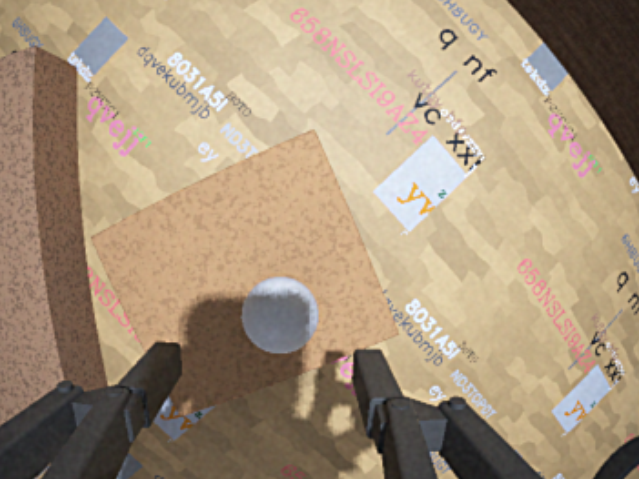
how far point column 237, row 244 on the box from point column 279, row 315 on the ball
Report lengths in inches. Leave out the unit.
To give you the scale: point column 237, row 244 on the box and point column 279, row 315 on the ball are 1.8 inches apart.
1.8
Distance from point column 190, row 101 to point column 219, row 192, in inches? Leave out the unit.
2.3
